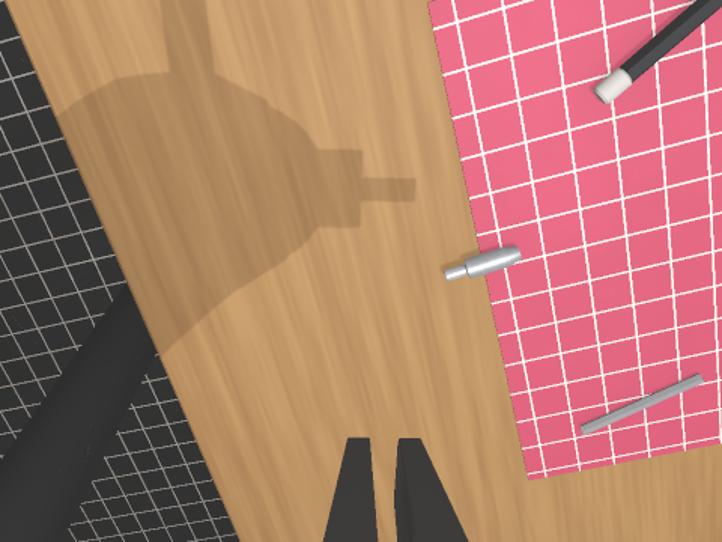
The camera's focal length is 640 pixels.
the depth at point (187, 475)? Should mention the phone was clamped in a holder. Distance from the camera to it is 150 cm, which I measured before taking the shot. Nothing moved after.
That's 150 cm.
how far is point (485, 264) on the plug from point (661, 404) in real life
13.8 cm
